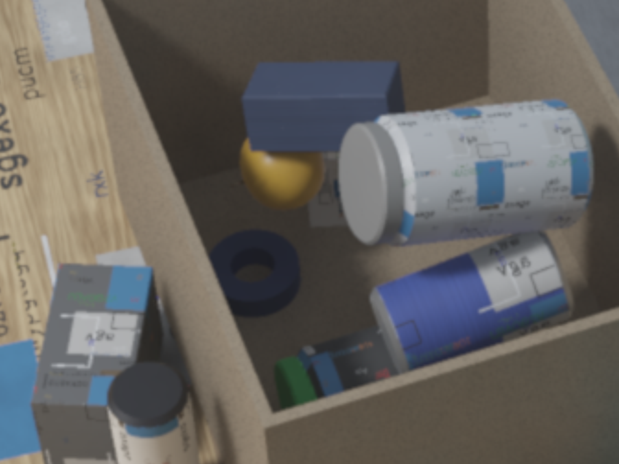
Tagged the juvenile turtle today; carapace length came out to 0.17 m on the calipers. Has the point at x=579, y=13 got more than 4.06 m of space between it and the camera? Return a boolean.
false

